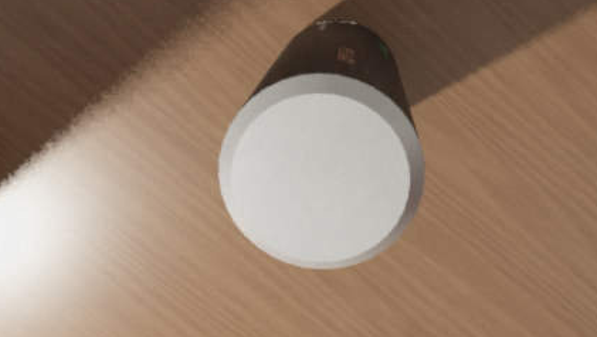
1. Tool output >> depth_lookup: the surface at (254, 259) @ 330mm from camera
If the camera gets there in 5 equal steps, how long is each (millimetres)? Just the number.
66
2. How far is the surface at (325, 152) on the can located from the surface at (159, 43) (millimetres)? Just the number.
156
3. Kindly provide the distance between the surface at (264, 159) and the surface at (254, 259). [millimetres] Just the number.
165
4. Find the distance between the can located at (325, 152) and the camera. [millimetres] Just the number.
170
